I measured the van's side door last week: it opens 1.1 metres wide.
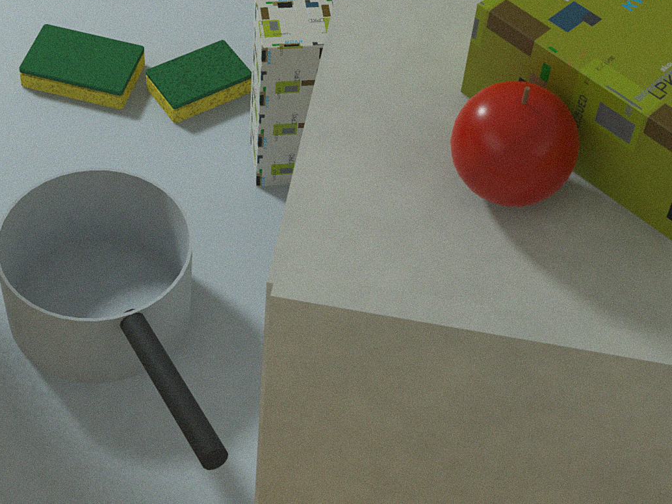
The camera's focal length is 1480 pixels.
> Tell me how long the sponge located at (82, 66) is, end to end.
0.12 metres
